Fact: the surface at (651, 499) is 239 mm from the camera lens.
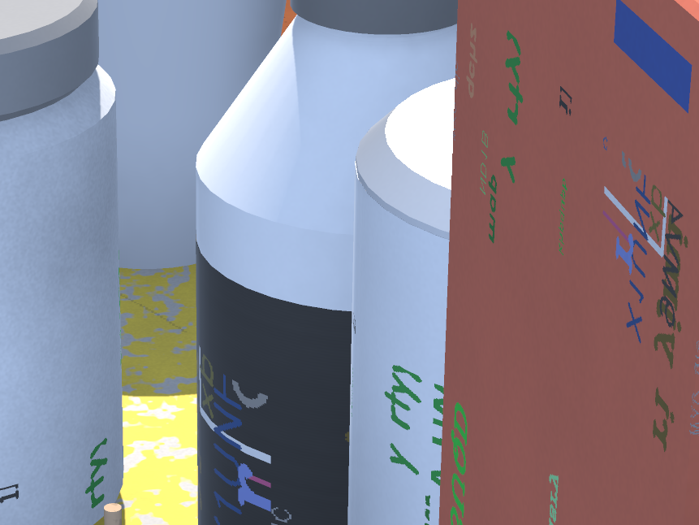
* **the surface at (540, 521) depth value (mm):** 273
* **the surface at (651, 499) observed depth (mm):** 239
